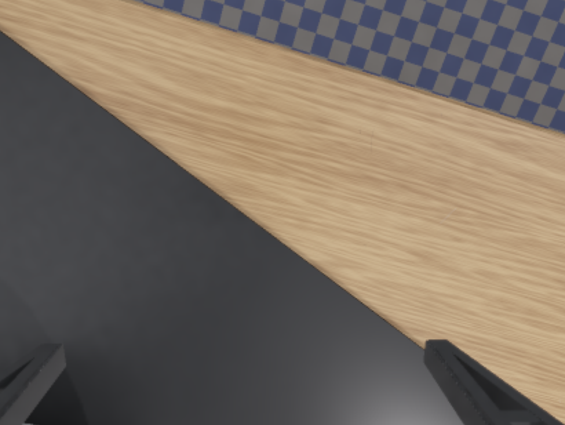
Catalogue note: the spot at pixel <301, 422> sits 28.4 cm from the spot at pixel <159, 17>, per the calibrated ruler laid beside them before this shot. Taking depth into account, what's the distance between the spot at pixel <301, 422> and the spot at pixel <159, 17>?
28.4 cm
